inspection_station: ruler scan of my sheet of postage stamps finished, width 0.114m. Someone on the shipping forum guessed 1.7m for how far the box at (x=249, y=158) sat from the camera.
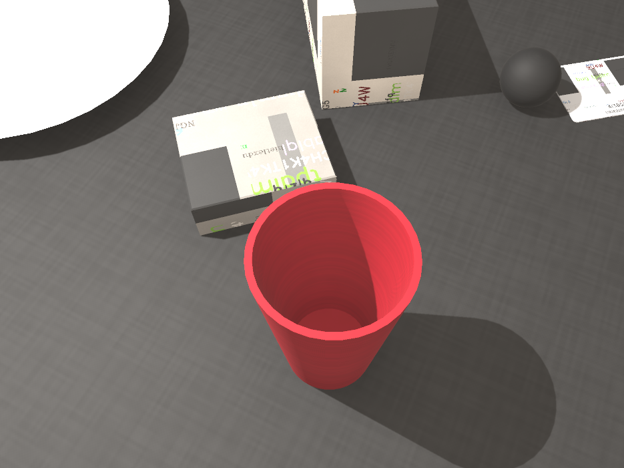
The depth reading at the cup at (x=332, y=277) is 0.278m.
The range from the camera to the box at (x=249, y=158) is 0.328m.
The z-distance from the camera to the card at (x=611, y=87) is 0.393m.
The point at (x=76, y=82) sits 0.397m from the camera.
